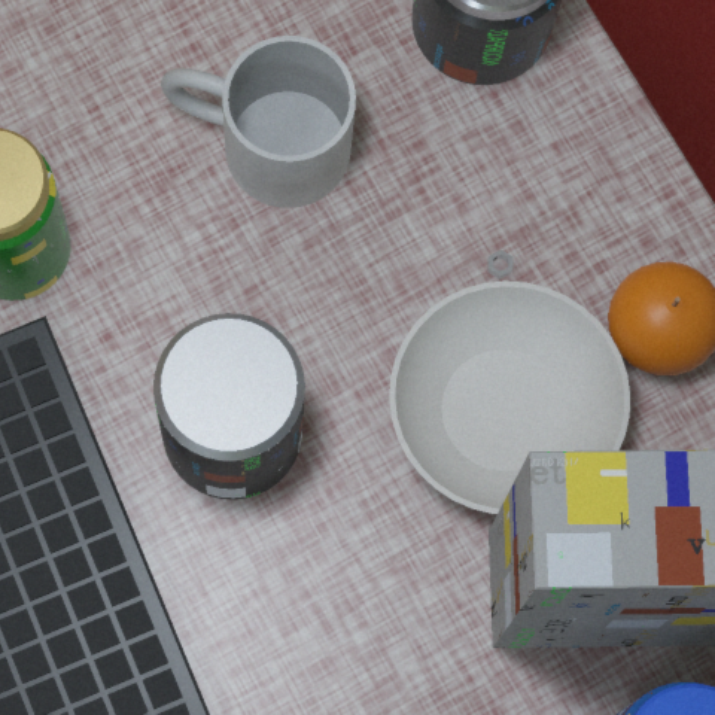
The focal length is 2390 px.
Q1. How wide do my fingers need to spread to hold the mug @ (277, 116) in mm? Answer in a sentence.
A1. I'd put it at 79 millimeters.

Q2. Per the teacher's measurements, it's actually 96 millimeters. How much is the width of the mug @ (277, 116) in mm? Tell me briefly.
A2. 96 millimeters

